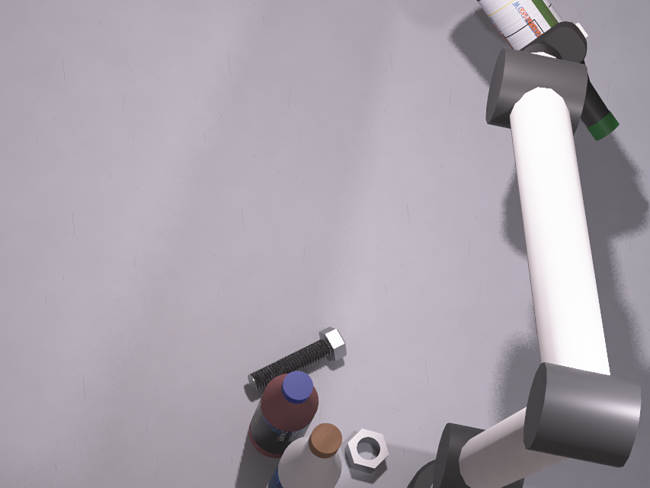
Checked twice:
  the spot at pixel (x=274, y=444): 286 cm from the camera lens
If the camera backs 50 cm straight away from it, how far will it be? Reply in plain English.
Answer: Going by the figure you gave, it's 336 cm.
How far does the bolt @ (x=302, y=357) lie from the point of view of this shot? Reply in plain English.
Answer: That's 293 cm.
